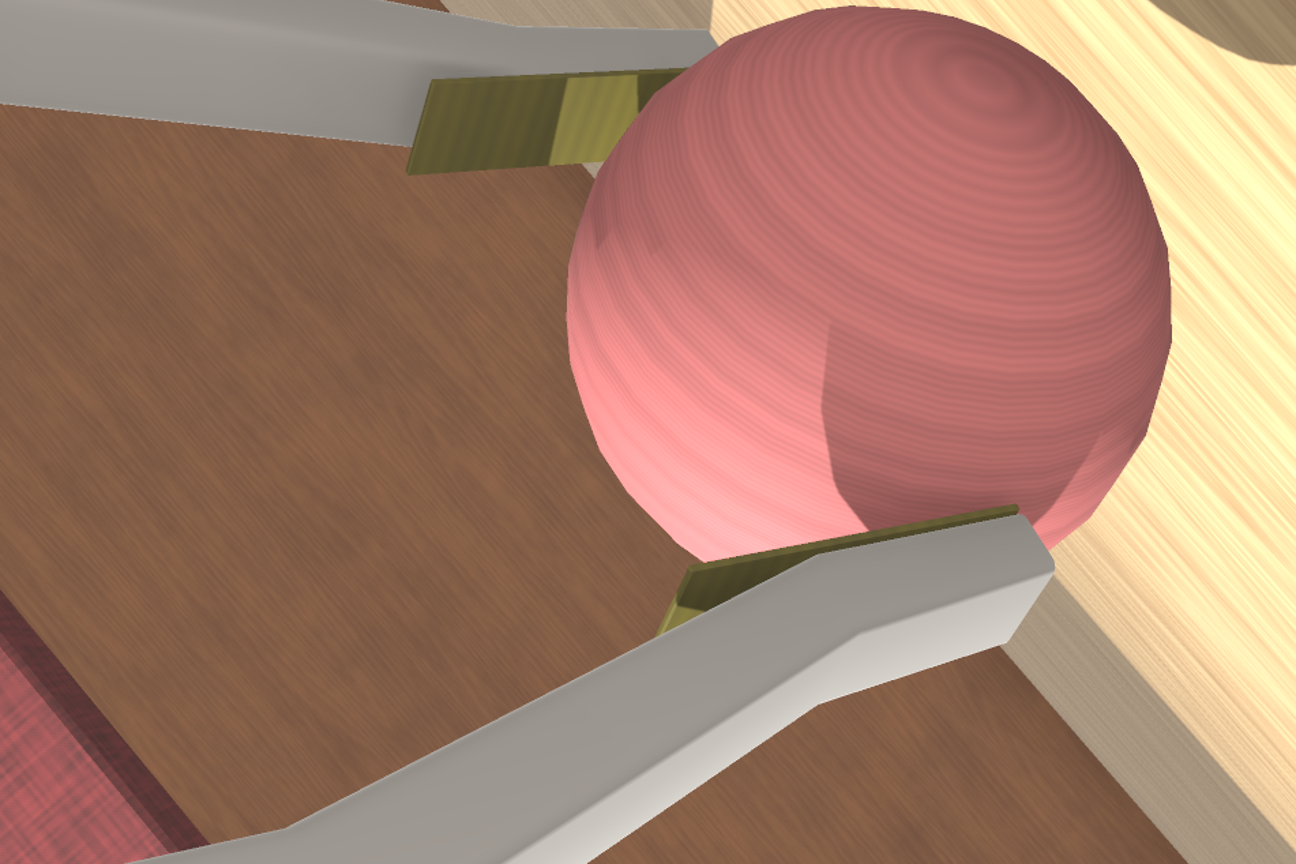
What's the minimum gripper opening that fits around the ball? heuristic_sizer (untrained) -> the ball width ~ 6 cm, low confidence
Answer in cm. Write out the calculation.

Distance from the camera ≈ 22.2 cm
Edges: (567, 291), (1168, 270)
Size in the image = sqrt((1168 - 567)^2 + (291 - 270)^2) = 601 px
Focal length ≈ 2110 px
True size = distance from the camera * size in the image / focal length = 22.2 * 601 / 2110 = 6.3 cm
